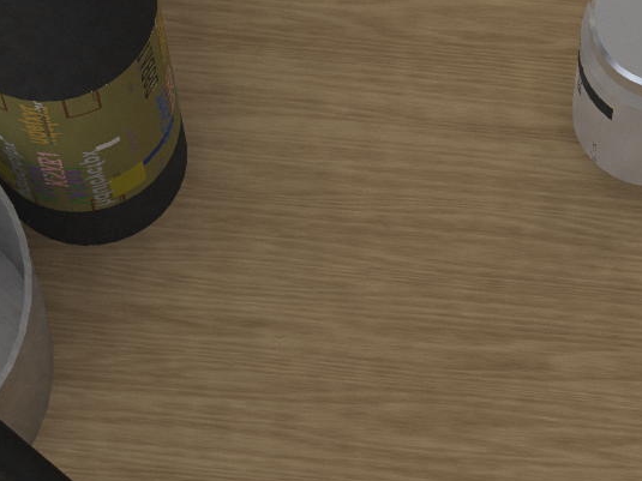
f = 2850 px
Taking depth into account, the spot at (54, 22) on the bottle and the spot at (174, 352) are 0.23 m apart.
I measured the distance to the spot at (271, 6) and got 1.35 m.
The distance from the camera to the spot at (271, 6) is 1.35 m.
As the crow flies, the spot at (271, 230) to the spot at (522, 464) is 0.16 m.
